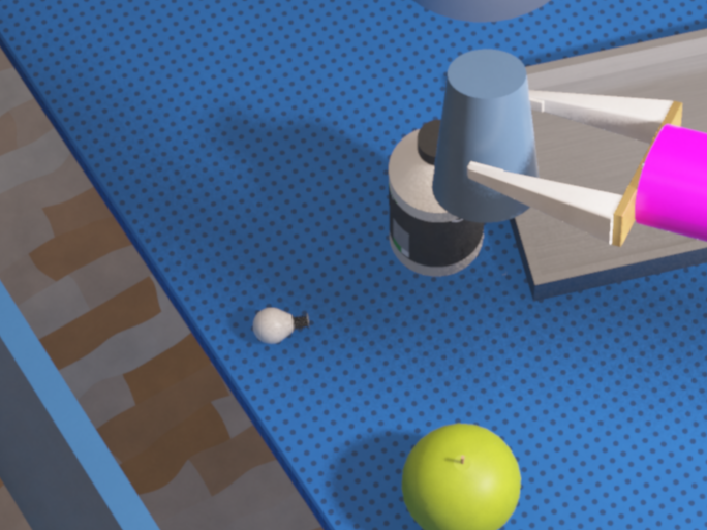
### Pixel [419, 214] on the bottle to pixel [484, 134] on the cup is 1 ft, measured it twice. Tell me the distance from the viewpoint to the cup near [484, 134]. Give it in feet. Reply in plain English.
The cup near [484, 134] has a depth from the camera of 5 ft.

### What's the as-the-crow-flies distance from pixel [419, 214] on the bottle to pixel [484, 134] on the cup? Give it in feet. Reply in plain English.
The straight-line distance between pixel [419, 214] on the bottle and pixel [484, 134] on the cup is 1 ft.

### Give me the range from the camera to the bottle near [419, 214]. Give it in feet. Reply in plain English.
The camera is separated from the bottle near [419, 214] by 6 ft.

